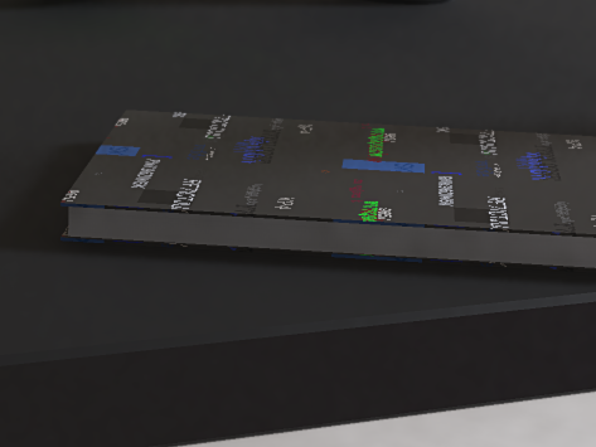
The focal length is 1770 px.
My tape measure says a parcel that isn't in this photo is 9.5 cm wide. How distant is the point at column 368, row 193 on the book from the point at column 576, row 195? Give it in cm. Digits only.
6.4
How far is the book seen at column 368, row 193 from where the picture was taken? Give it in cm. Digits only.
53.3
